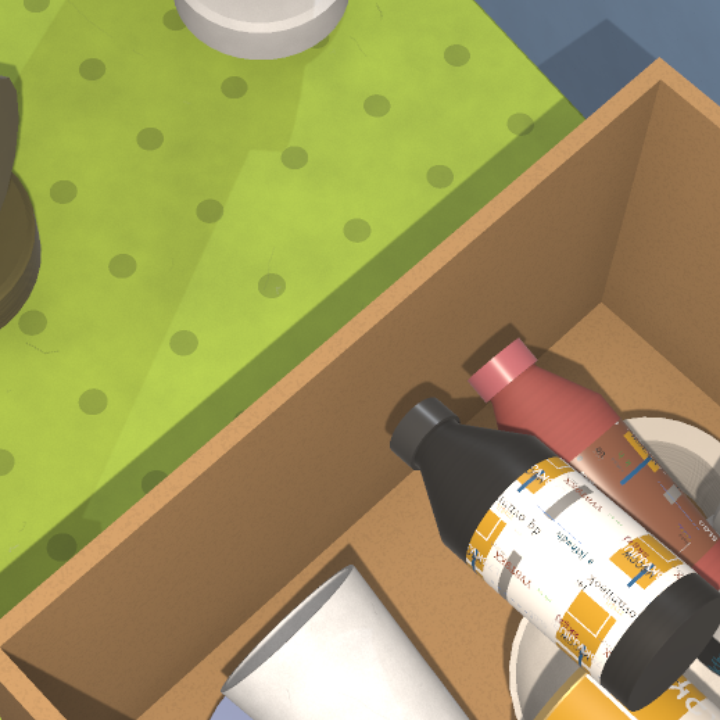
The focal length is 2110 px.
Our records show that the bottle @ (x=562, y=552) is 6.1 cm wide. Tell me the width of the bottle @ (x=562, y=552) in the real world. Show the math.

True size = 6.1 cm (given)
There's nothing to calculate: the width is 6.1 cm.
